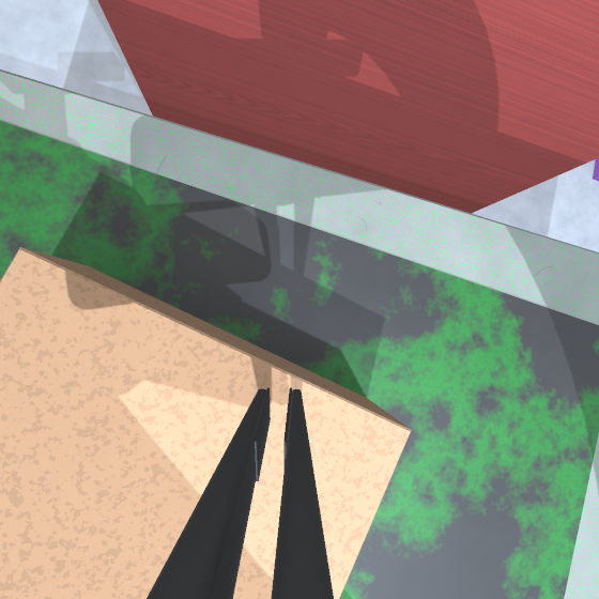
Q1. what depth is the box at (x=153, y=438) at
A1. 119 mm.

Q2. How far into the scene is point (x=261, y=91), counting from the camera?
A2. 623 mm.

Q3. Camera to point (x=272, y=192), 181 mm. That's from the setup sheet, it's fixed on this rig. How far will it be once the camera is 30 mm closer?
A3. 151 mm.

